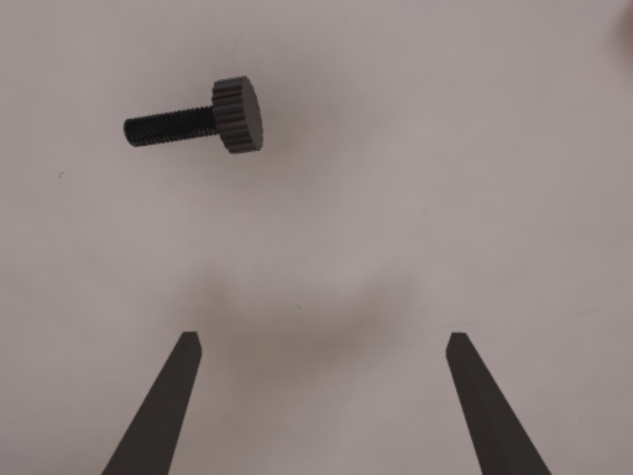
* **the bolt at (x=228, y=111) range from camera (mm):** 109
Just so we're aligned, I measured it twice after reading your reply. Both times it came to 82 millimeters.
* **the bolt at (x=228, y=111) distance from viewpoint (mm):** 82
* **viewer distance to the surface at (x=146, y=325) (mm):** 156
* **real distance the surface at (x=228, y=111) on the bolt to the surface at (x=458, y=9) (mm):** 59
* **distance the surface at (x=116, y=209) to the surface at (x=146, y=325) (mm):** 61
